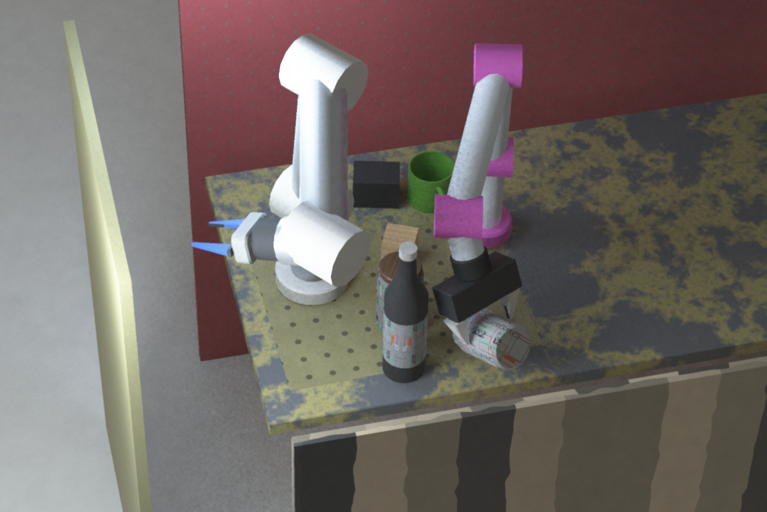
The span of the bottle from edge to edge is 0.07 m.
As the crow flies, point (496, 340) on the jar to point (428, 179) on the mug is 0.53 m.
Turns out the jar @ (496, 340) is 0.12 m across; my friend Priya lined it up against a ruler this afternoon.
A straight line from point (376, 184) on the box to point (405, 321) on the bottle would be 0.47 m long.
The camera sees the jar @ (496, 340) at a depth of 4.1 m.
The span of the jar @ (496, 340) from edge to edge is 0.12 m.
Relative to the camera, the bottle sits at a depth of 4.07 m.
